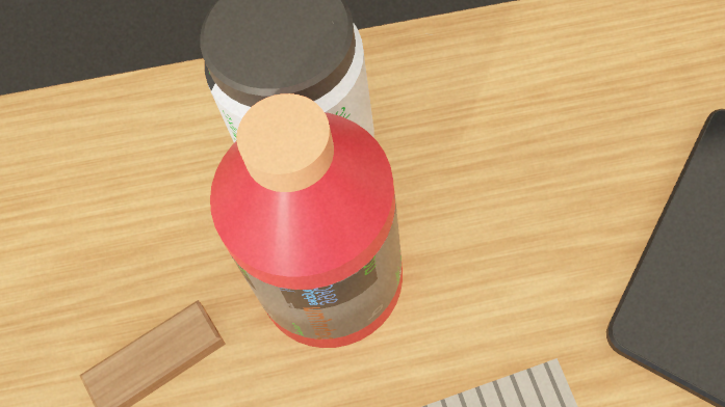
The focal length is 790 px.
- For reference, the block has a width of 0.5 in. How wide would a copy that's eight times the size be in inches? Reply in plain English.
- Going by the figure you gave, it's 4 in.
